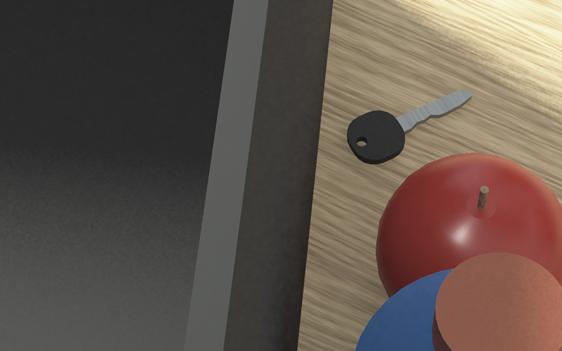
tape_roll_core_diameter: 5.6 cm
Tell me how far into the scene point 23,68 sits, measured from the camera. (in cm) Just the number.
54.4
